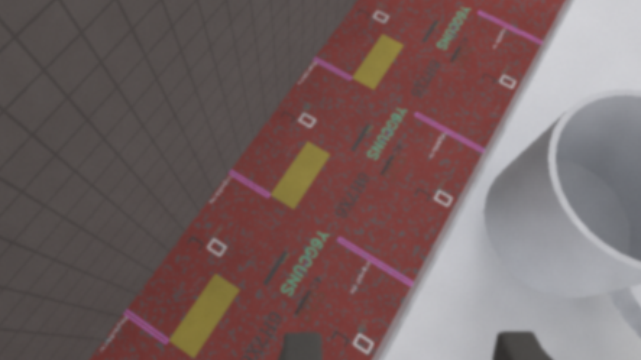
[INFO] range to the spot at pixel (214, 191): 37 inches.
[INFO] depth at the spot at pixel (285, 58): 35 inches.
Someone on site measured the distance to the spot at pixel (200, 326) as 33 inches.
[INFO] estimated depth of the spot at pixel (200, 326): 33 inches.
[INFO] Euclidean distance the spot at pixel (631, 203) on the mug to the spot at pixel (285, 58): 27 inches.
